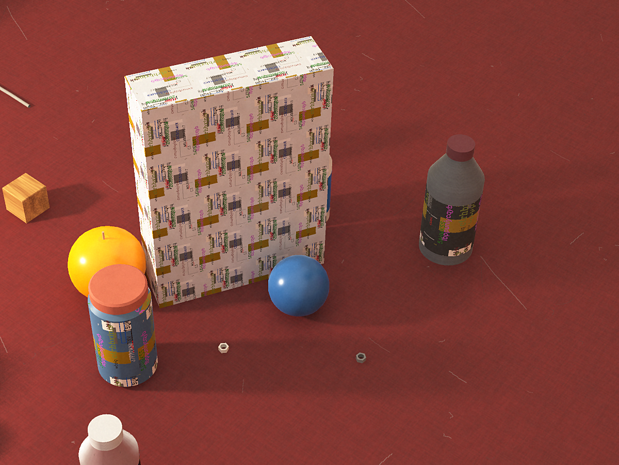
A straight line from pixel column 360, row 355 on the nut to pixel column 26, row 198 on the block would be 0.432 m long.
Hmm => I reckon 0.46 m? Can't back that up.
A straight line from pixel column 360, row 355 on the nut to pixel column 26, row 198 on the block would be 0.432 m long.
